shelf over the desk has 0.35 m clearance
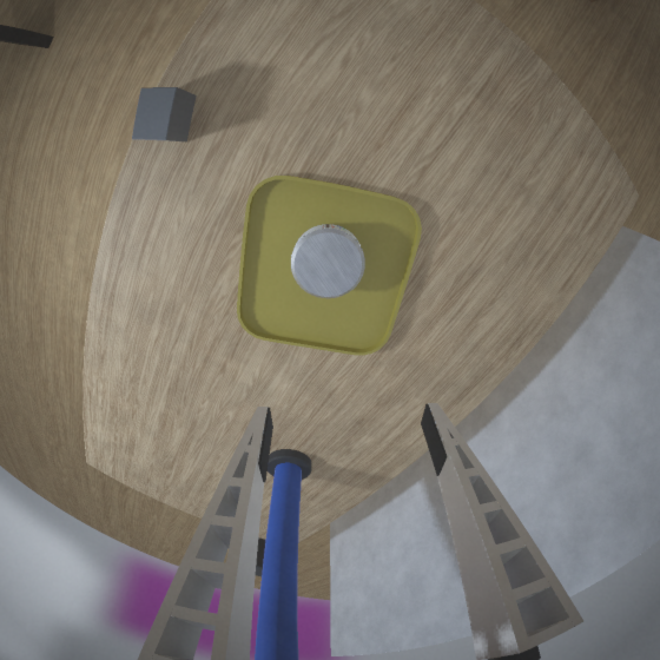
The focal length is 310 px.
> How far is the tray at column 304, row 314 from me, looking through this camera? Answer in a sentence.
The tray at column 304, row 314 sits 0.418 m from the camera.
